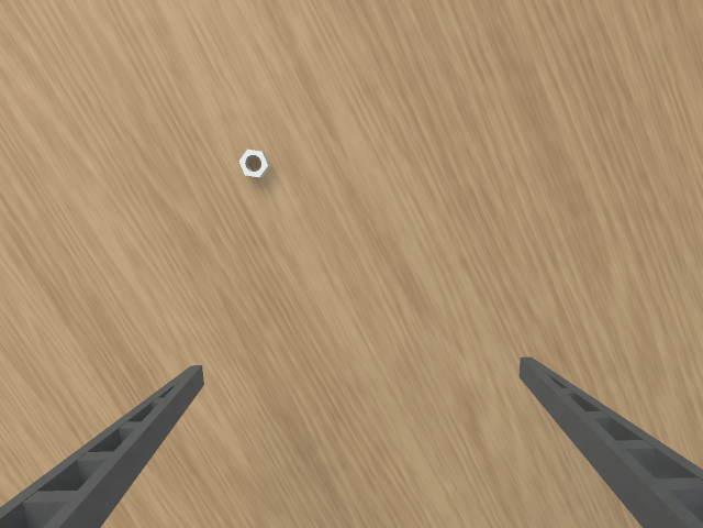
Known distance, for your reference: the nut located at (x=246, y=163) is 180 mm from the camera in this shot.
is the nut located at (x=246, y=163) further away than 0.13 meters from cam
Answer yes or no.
Yes

